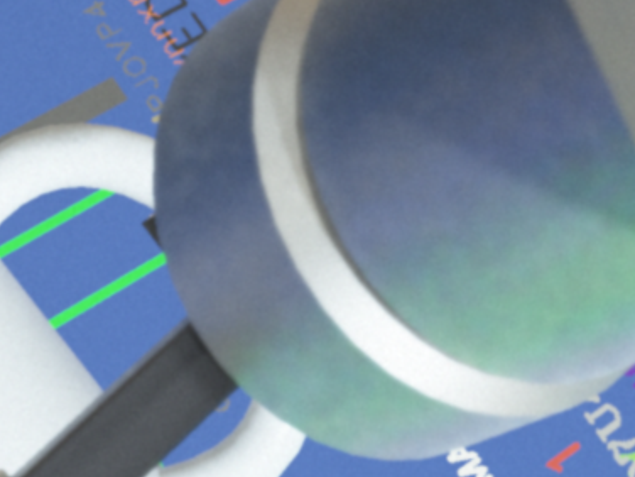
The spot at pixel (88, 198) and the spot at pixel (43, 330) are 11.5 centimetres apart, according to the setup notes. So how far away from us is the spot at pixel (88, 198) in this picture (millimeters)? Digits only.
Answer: 395
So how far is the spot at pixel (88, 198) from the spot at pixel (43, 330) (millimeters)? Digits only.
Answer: 115
